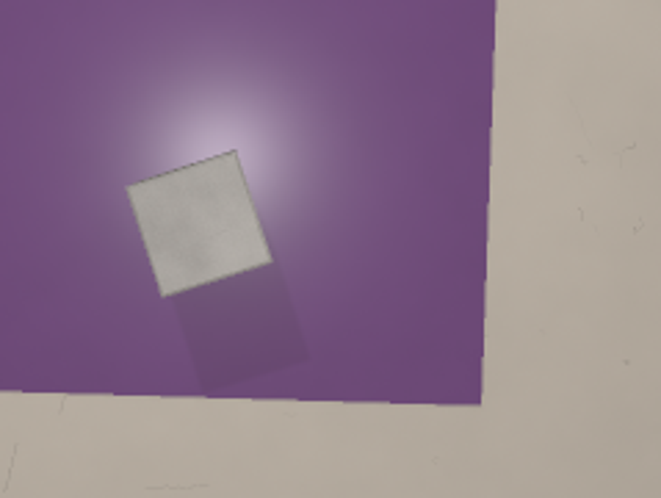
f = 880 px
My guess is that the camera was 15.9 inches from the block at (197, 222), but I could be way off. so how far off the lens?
14.5 inches.
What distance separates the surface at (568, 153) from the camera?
17.1 inches.
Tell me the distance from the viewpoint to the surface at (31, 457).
16.7 inches.
